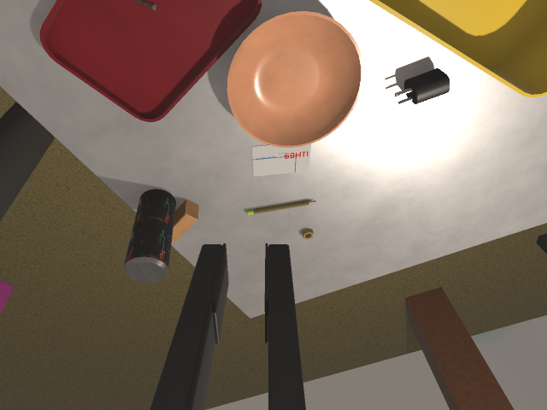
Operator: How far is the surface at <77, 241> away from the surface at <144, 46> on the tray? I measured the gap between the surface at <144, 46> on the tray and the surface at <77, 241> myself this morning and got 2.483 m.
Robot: I'll go with the given 2.483 m.
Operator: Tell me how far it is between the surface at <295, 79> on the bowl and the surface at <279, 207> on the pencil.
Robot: It comes to 0.284 m.
